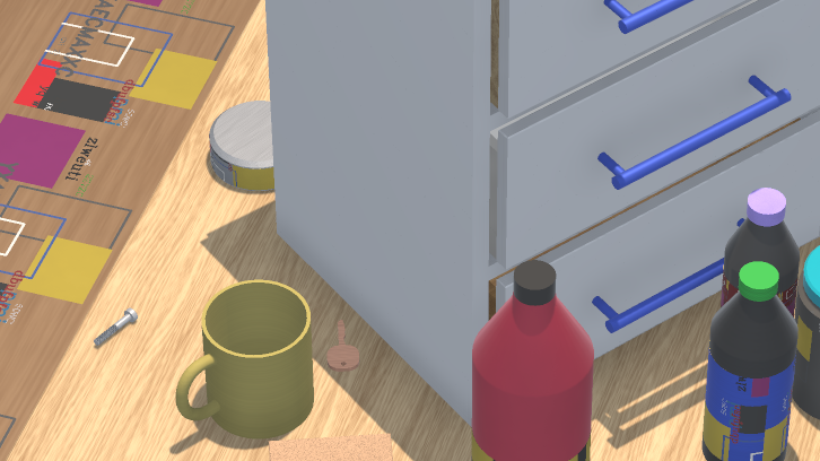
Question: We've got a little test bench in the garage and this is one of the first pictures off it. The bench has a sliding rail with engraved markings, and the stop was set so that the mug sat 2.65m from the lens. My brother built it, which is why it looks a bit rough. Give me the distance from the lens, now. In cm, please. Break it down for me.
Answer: Distance from the camera = 265.0 cm (your figure)
No estimate is needed, so the answer is 265.0 cm.
